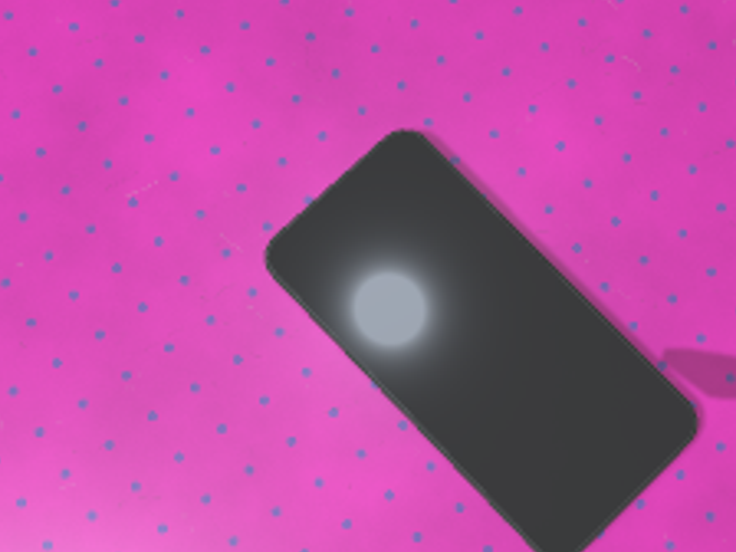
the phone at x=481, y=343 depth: 319 mm.
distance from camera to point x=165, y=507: 329 mm.
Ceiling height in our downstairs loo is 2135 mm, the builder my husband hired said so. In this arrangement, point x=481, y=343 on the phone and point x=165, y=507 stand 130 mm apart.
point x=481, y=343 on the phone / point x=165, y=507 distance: 130 mm.
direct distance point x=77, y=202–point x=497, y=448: 187 mm.
